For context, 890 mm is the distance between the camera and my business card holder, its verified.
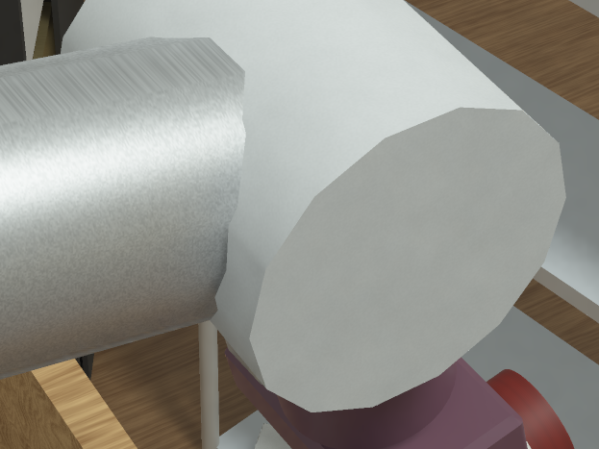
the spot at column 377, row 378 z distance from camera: 576 mm.
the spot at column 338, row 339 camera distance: 554 mm.
